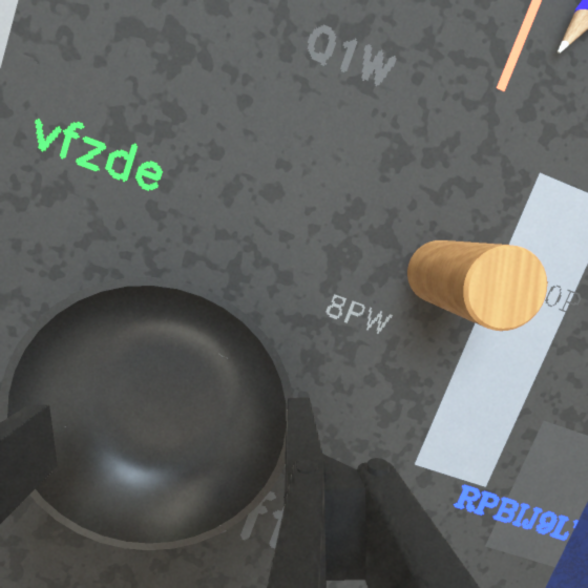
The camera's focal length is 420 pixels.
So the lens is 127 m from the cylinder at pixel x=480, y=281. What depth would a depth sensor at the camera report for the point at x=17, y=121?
161 mm
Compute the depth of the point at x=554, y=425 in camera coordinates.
196 mm
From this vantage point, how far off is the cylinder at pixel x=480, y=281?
That 127 m doesn't fit this picture. I'd estimate 127 mm.
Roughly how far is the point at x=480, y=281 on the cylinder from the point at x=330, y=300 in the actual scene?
67 mm
